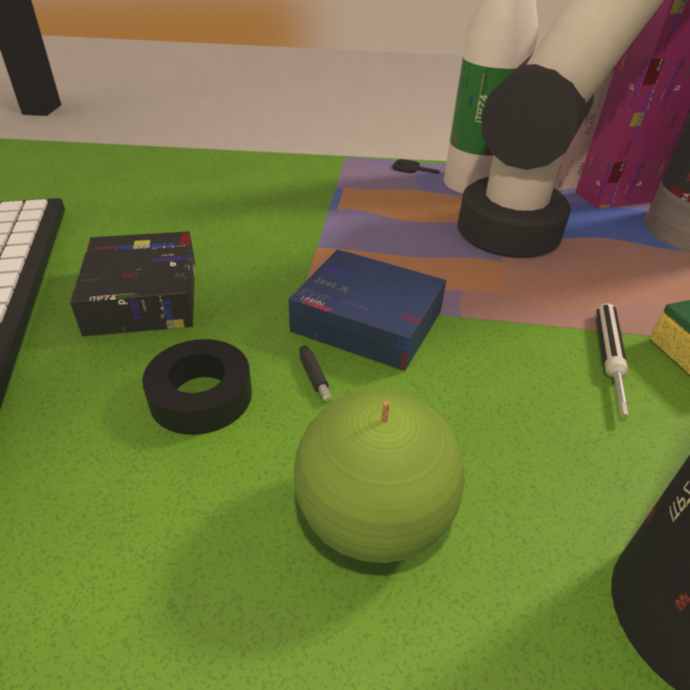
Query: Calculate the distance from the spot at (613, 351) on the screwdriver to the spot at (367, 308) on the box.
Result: about 15.8 centimeters
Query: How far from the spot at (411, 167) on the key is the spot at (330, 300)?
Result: about 28.6 centimeters
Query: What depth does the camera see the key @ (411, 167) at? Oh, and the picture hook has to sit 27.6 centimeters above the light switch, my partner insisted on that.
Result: about 58.4 centimeters
